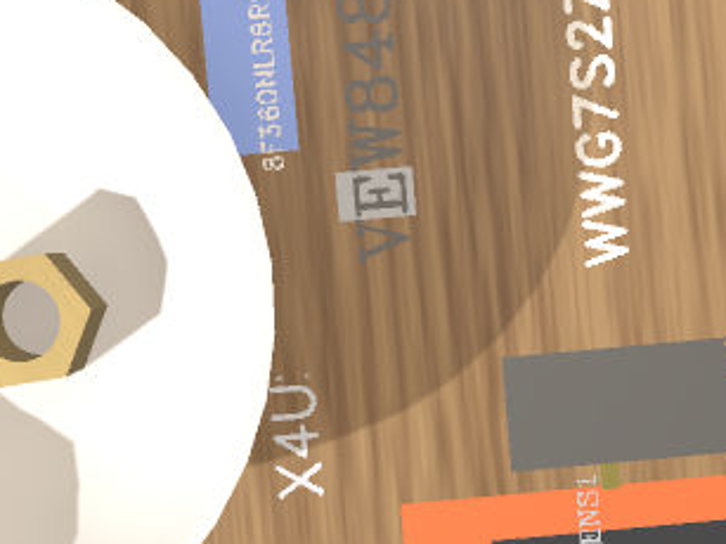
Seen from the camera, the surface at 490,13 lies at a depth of 26.9 centimeters.
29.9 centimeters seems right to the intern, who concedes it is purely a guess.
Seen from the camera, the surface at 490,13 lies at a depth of 26.9 centimeters.
